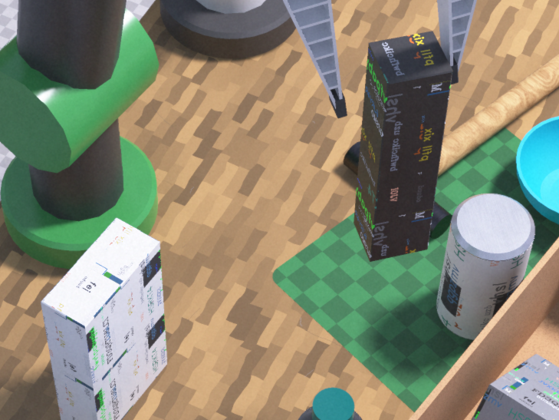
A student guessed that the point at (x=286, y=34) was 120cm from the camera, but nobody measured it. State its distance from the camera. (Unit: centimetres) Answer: 151.6 cm.
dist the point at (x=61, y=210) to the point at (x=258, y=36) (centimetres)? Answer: 27.6 cm.
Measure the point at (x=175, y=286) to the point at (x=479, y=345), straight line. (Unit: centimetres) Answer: 29.3 cm.
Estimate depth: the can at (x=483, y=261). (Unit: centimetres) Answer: 123.3 cm.
